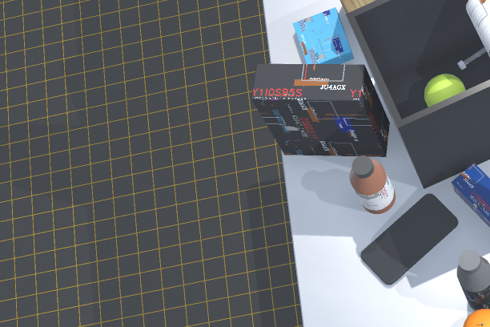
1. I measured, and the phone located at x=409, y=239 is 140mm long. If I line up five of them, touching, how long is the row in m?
Going by the figure you gave, it's 0.7 metres.
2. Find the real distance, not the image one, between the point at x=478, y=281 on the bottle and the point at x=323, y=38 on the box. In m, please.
I get 0.51 metres.
